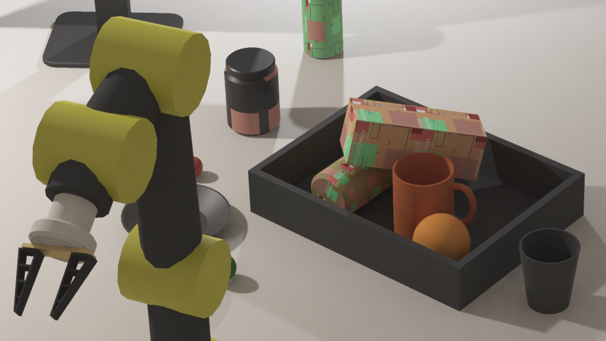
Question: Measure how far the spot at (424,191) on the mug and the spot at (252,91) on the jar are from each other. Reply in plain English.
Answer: Somewhere around 0.4 meters.

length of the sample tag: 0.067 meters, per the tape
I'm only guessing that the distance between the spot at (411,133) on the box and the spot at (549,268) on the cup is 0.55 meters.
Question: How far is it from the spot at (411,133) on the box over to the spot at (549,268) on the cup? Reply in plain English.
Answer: I get 0.33 meters.

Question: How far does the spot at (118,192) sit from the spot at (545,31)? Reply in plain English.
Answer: 1.33 meters or so.

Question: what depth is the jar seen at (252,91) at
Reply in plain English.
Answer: Close to 3.79 meters.

